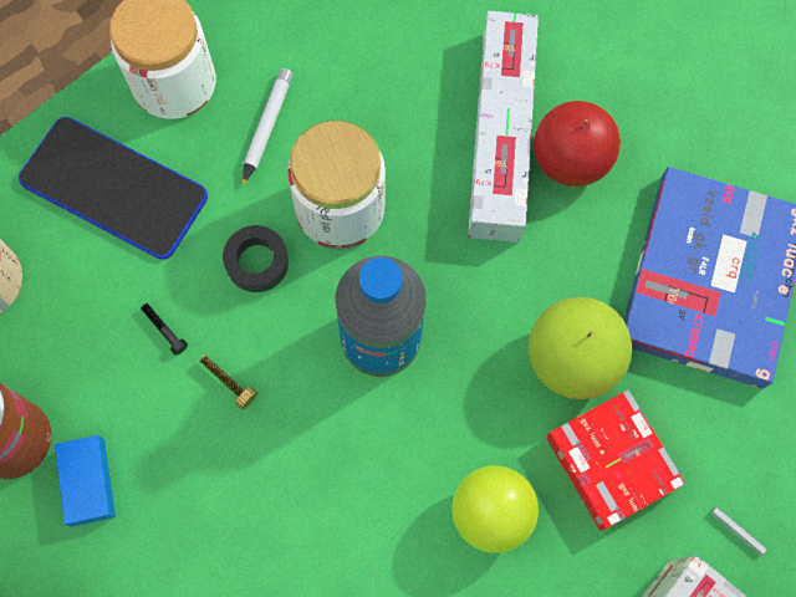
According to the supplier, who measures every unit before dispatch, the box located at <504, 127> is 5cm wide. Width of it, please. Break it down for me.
Real size: about 5.0 cm (as stated)
There's nothing to calculate: the width is 5.0 cm.
